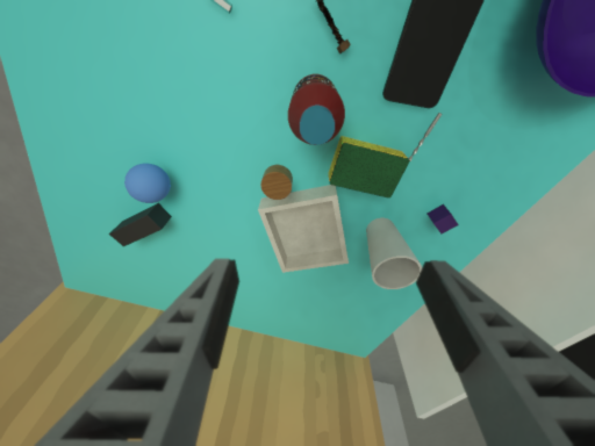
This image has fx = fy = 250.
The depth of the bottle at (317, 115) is 20.9 centimetres.
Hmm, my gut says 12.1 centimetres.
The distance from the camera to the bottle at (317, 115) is 20.9 centimetres.
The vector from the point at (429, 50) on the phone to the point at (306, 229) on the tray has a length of 28.4 centimetres.
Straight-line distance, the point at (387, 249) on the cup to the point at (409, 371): 54.9 centimetres.
